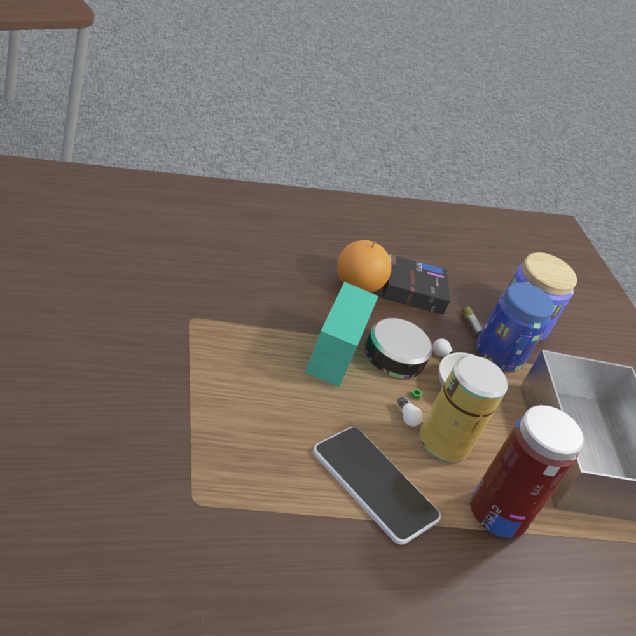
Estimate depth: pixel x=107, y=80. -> About 296.5 cm
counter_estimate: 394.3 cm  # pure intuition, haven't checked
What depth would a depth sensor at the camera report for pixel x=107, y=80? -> About 296.5 cm
